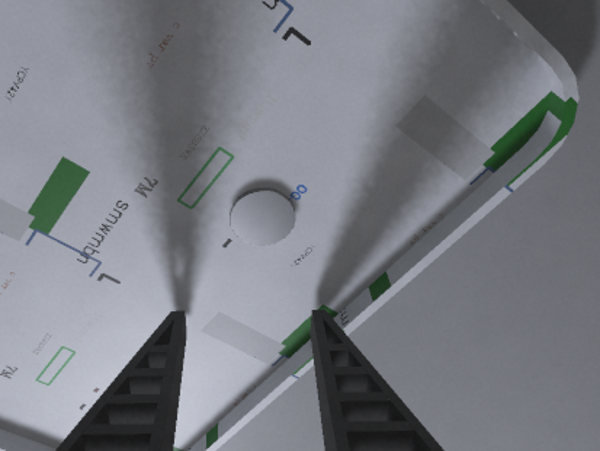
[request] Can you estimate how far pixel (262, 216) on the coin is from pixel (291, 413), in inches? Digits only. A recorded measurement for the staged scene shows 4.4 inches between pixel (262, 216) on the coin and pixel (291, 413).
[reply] 4.4
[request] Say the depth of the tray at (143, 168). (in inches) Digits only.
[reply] 6.8
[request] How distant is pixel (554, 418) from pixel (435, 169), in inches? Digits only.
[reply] 6.2
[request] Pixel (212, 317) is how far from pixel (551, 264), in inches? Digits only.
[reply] 5
